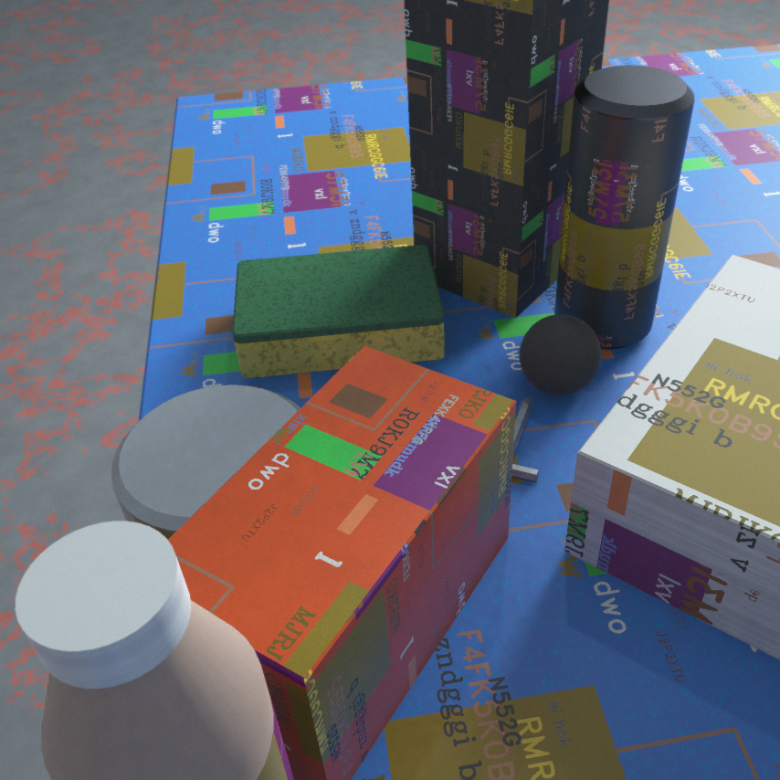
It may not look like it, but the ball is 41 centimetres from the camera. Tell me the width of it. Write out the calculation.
Distance from the camera = 41.0 cm (your figure)
Endpoints: (520, 354), (600, 354)
Size in pixels = 600 - 520 = 80 px
Focal length ≈ 860 px
Real size = distance from the camera * size in pixels / focal length = 41.0 * 80 / 860 = 3.8 cm
